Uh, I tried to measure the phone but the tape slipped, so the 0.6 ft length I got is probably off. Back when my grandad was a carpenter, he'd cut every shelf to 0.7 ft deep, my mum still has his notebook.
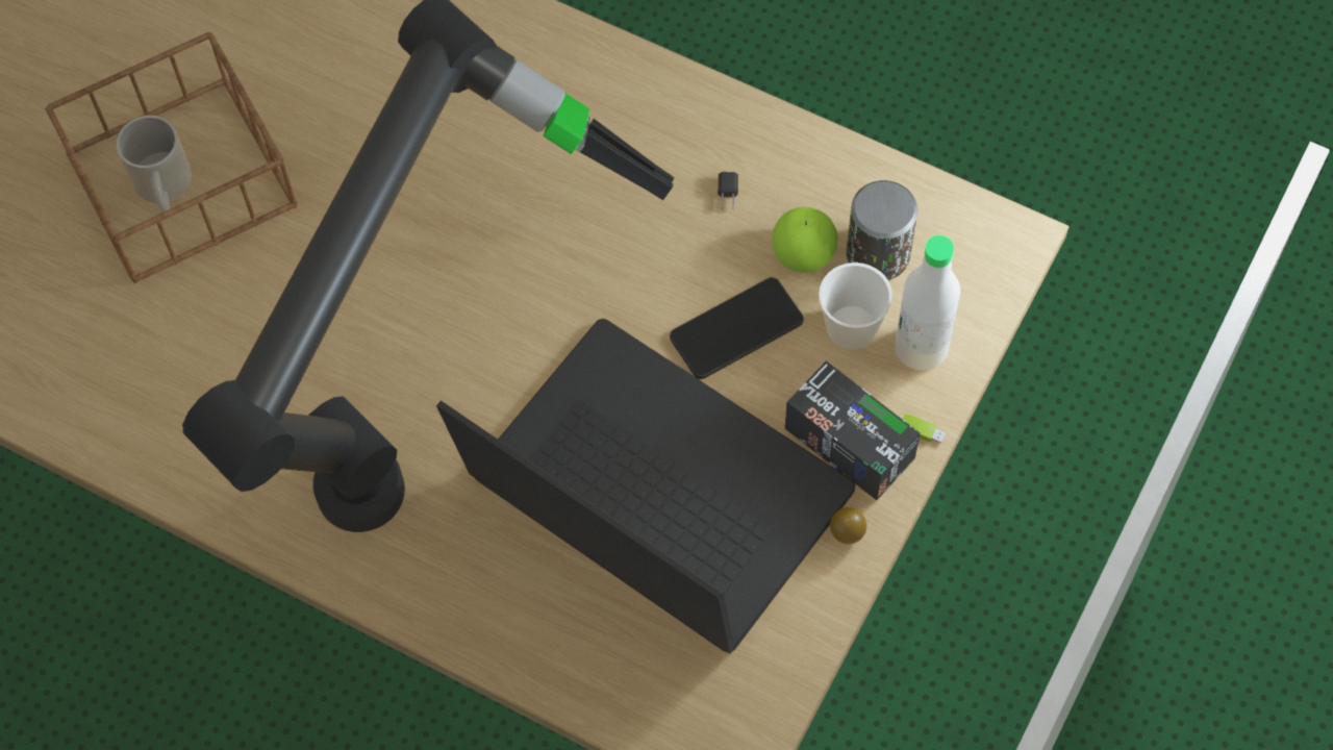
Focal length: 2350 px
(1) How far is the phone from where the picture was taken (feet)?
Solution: Roughly 8.7 ft.
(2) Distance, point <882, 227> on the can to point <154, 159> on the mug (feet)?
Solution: That's roughly 2.8 ft.
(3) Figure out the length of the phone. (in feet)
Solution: Approximately 0.5 ft.
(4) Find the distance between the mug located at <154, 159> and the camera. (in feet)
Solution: 9.1 ft from the camera.
